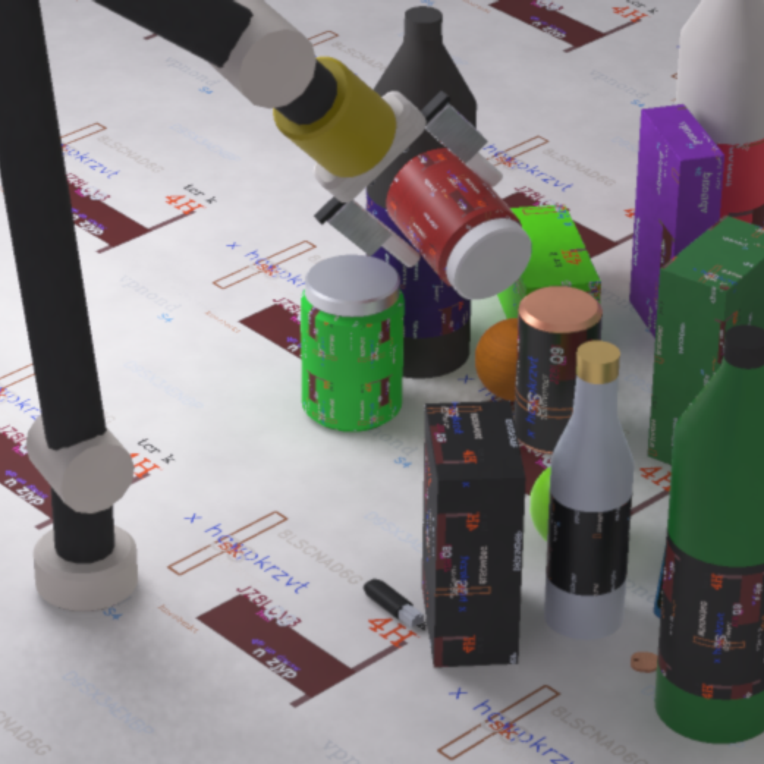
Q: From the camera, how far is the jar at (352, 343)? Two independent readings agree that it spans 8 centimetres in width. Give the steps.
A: Real size = 8.0 cm (given)
Edge pixels: (301, 343), (402, 343)
Size in pixels = 402 - 301 = 101 px
Focal length ≈ 3090 px
Depth = focal length * real size / size in pixels = 3090 * 8.0 / 101 = 244.8 cm
